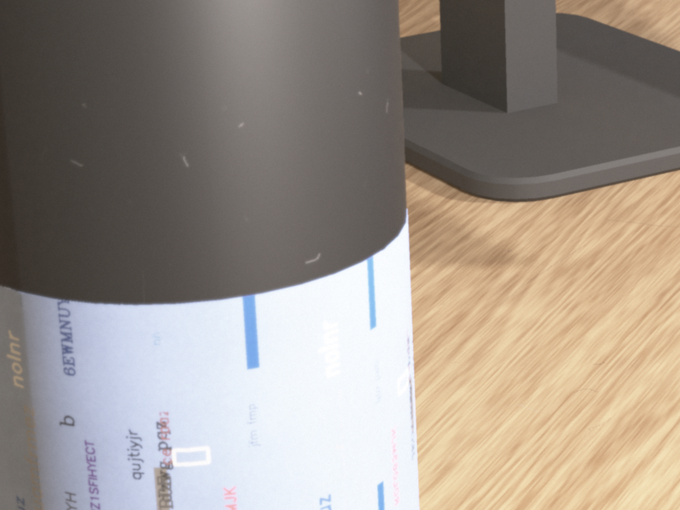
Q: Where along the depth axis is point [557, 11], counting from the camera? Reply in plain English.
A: Measured from the camera, point [557, 11] is 48.3 inches away.
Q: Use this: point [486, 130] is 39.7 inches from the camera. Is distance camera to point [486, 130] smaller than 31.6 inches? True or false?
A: False
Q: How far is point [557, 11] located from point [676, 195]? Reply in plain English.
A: From point [557, 11] to point [676, 195] it is 11.5 inches.
